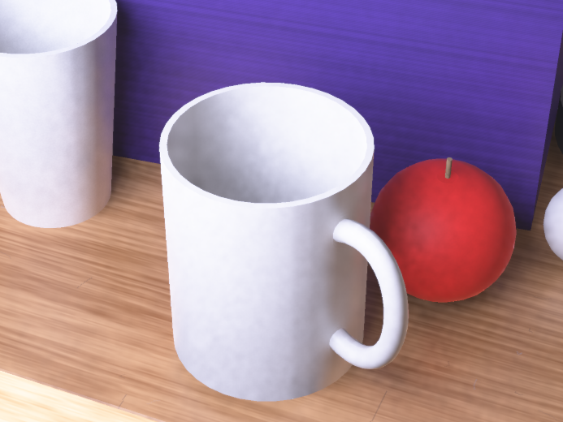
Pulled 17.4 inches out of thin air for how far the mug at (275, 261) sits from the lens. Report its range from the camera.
Around 20.4 inches
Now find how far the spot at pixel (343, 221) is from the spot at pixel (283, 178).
Around 3.4 inches
